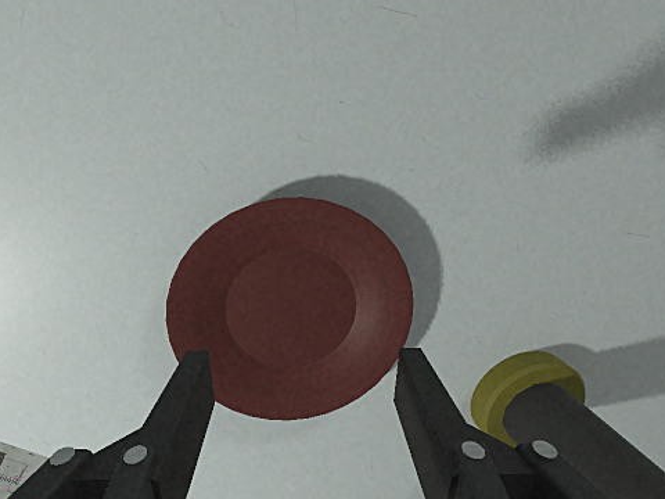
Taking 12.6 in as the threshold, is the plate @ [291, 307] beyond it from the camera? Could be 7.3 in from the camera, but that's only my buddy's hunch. No.
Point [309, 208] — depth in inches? Somewhere near 8.8 in.
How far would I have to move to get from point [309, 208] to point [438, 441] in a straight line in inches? Estimated: 6.3 in.
